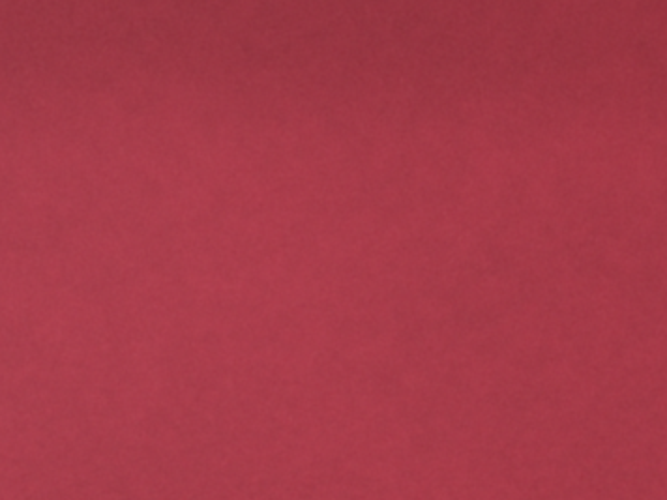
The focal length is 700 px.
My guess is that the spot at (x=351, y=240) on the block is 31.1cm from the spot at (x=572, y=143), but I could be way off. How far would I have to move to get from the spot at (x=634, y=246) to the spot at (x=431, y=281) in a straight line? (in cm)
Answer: 0.9
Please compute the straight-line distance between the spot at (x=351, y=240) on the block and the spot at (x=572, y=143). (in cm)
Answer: 1
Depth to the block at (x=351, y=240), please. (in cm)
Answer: 3
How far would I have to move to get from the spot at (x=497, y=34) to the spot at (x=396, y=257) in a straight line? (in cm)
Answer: 1
